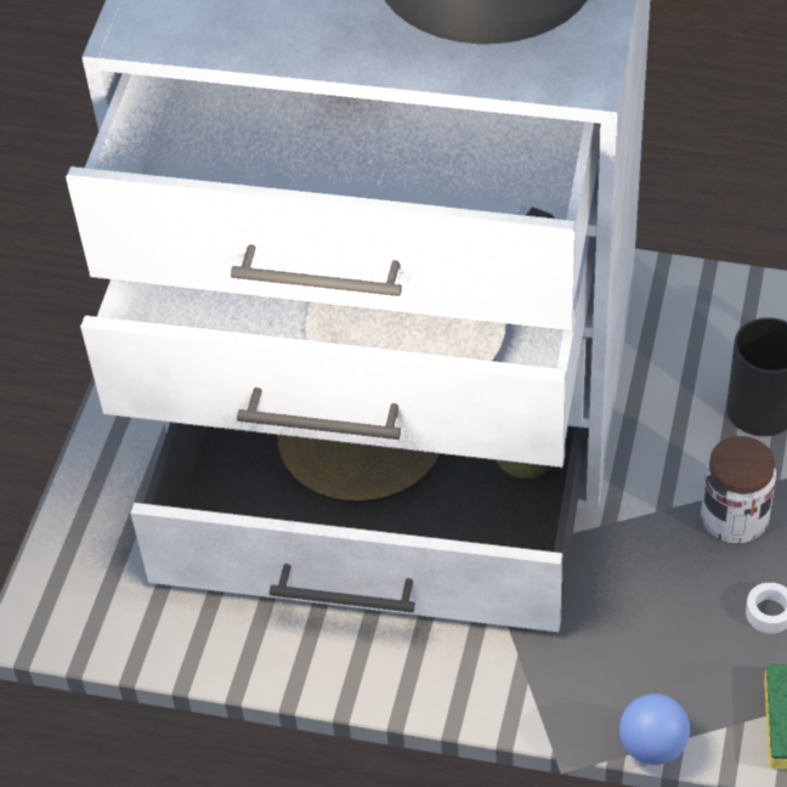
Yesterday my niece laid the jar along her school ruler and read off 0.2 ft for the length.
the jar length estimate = 0.2 ft
